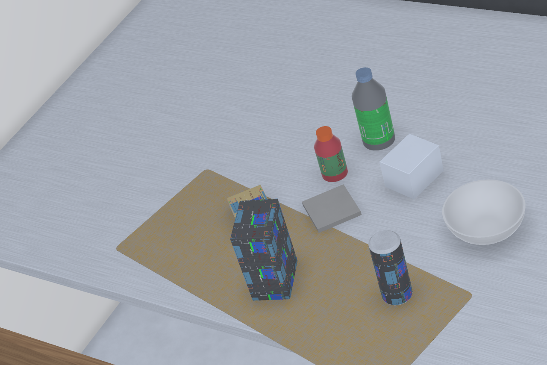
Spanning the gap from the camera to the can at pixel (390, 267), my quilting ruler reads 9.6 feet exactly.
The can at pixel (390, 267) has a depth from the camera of 9.6 feet.
